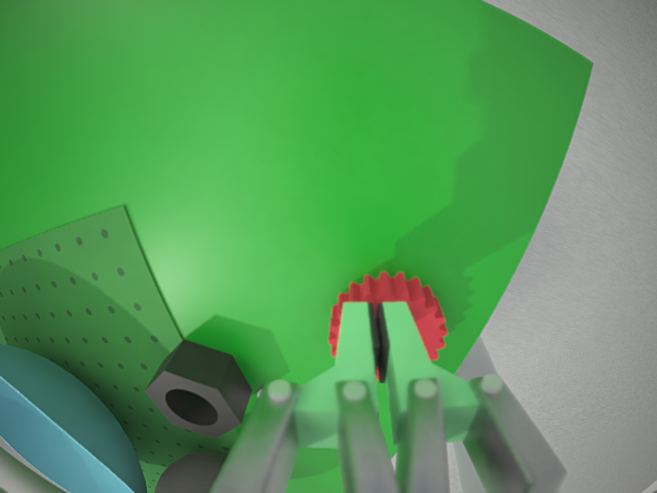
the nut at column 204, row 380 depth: 11.6 centimeters
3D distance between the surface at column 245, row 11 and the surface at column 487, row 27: 7.1 centimeters
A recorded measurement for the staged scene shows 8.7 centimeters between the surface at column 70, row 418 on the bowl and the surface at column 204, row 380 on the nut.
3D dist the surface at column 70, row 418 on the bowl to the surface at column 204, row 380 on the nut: 8.7 centimeters
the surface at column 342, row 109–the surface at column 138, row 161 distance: 7.8 centimeters
